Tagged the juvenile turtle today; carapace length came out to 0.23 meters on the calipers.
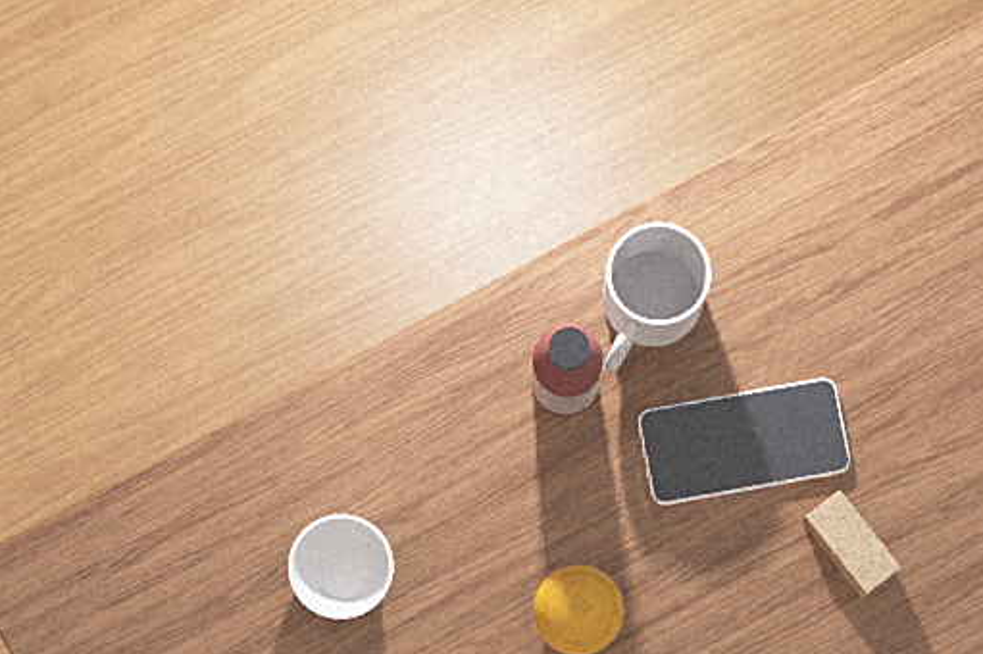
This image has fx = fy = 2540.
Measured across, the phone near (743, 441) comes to 0.08 meters.
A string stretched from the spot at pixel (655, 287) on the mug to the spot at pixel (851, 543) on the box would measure 0.25 meters.
